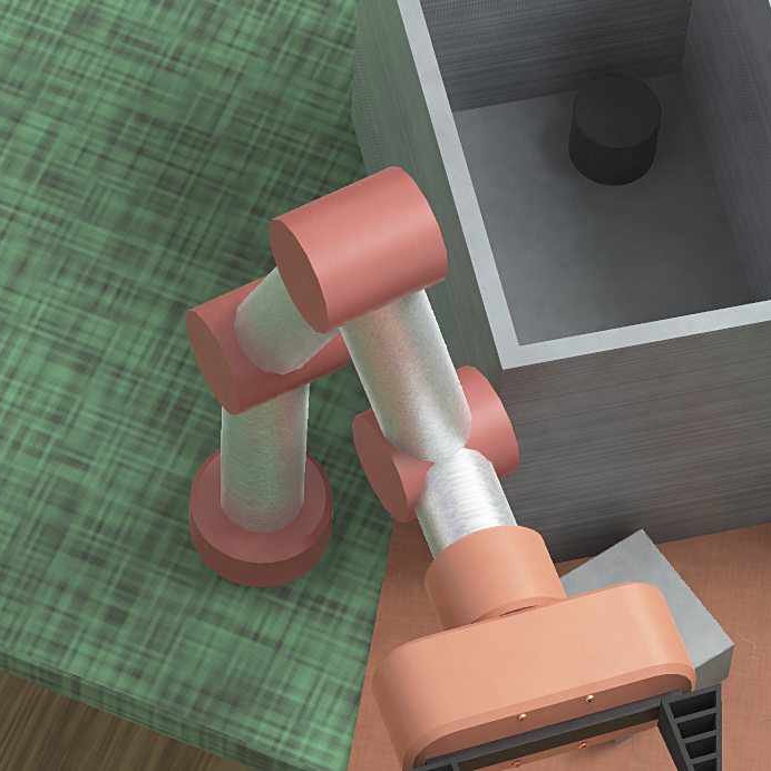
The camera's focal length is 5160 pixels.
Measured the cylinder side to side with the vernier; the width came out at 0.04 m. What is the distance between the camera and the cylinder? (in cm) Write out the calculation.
True size = 4.0 cm (as stated)
Edge pixels: (571, 123), (657, 136)
Size in the image = √((657 - 571)² + (136 - 123)²) = 87 px
Distance = focal length × true size / size in the image = 5160 × 4.0 / 87 = 237.2 cm
